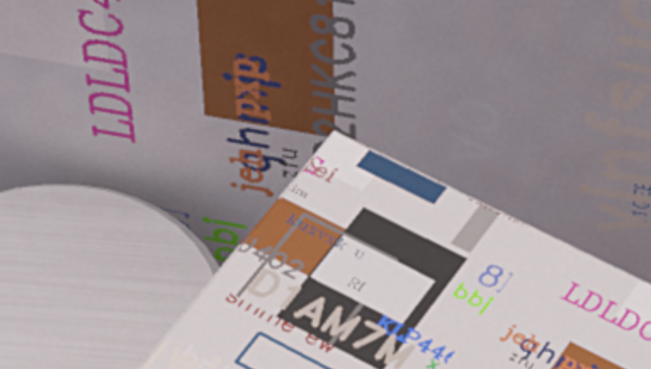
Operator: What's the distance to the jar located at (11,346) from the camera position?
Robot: 16.7 inches
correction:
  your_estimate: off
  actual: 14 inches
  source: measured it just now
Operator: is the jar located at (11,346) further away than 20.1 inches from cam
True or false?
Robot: False
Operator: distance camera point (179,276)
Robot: 14.3 inches
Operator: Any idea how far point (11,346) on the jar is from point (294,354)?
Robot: 3.6 inches
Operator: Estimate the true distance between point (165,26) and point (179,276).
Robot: 1.4 inches
